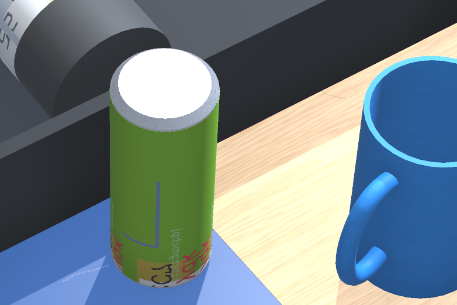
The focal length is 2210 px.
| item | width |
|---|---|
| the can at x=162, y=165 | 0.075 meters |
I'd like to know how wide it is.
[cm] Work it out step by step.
Physical span = 7.5 cm (given)
There's nothing to calculate: the width is 7.5 cm.
